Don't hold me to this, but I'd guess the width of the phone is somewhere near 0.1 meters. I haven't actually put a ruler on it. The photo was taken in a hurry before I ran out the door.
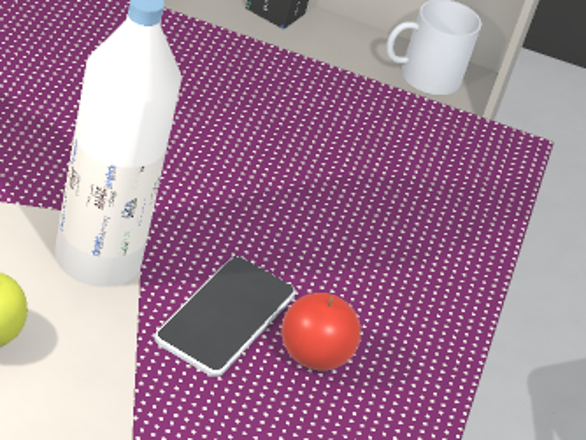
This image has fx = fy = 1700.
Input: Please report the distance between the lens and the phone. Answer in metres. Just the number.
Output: 1.64
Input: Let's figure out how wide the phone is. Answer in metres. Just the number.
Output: 0.08
